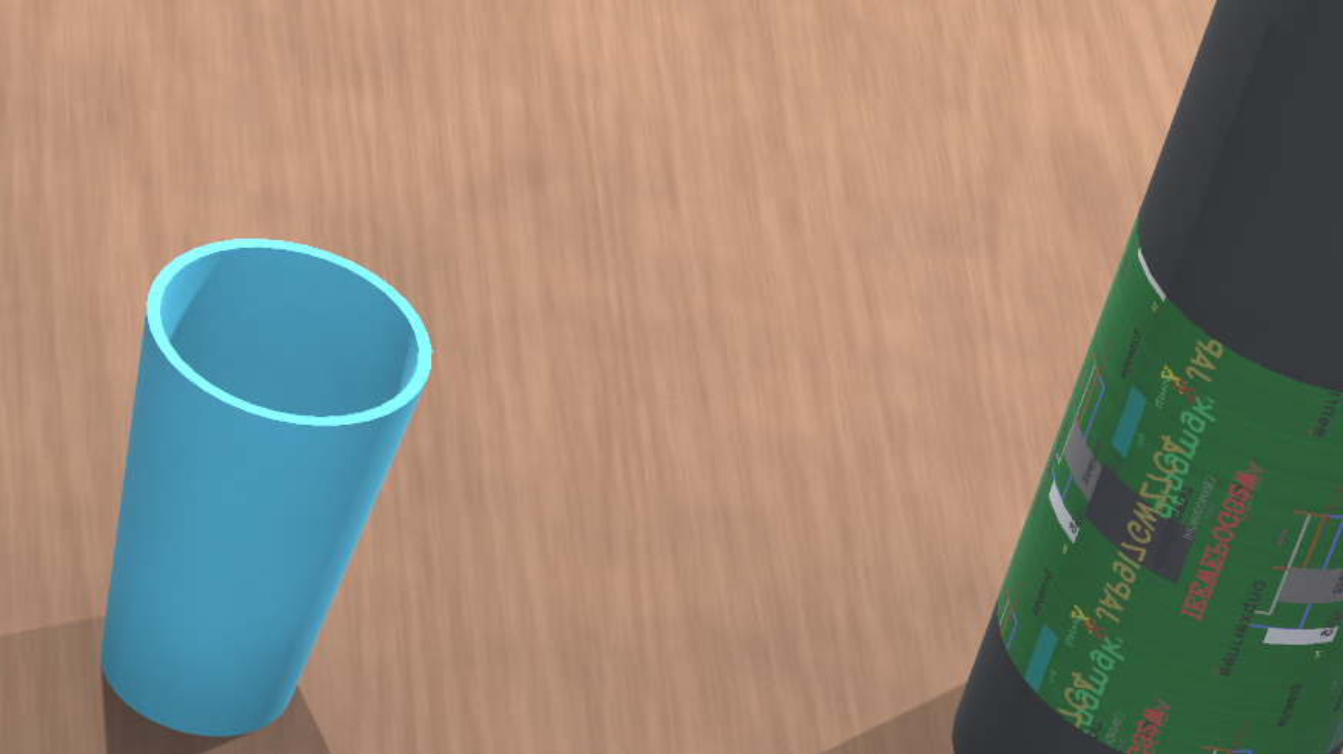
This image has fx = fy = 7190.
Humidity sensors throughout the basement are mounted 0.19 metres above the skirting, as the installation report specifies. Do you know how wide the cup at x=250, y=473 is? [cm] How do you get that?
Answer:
Distance ~ 161.1 cm
Opposite edges: (125, 472), (371, 505)
Span in pixels = sqrt((371 - 125)**2 + (505 - 472)**2) = 248 px
Physical span = distance * span in pixels / focal length = 161.1 * 248 / 7190 = 5.6 cm
